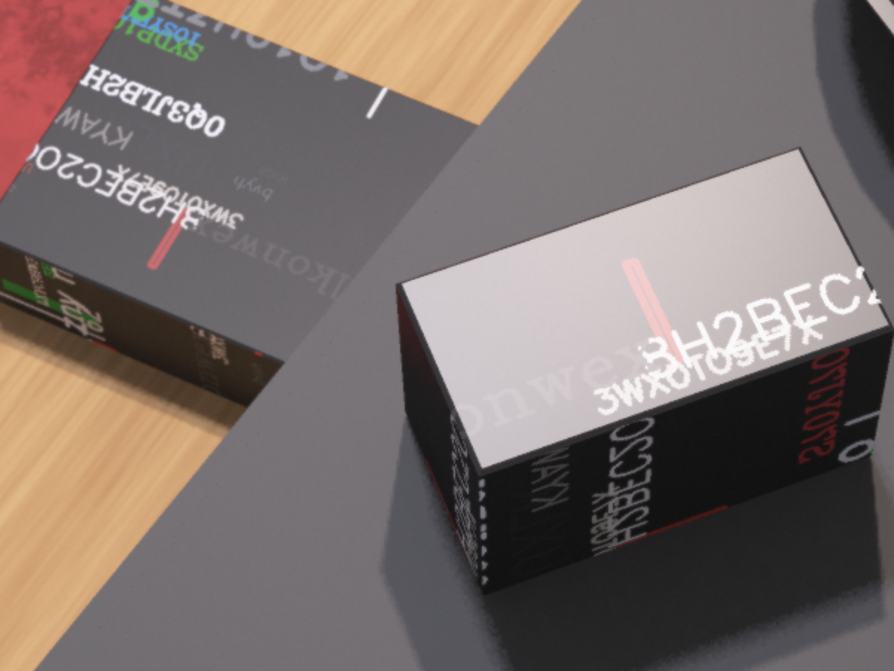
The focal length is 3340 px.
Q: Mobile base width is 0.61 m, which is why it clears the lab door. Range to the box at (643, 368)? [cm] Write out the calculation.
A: True span ≈ 7.7 cm
Edges: (419, 447), (871, 284)
Apparent span = √((871 - 419)² + (447 - 284)²) = 480 px
Depth = focal length × true span / apparent span = 3340 × 7.7 / 480 = 53.6 cm
